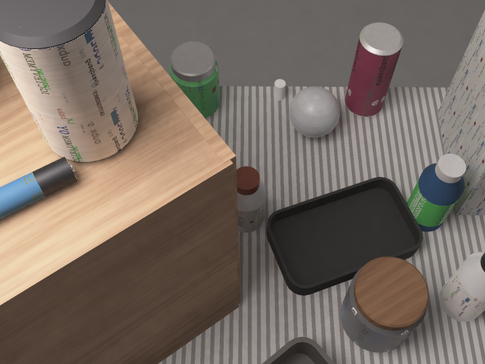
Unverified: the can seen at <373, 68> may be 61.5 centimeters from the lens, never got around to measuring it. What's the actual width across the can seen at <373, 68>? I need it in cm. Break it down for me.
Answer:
Distance: about 75.4 cm
Edges: (353, 63), (392, 75)
Size in pixels = sqrt((392 - 353)^2 + (75 - 63)^2) = 41 px
Focal length: about 600 px
True size = distance * size in pixels / focal length = 75.4 * 41 / 600 = 5.2 cm
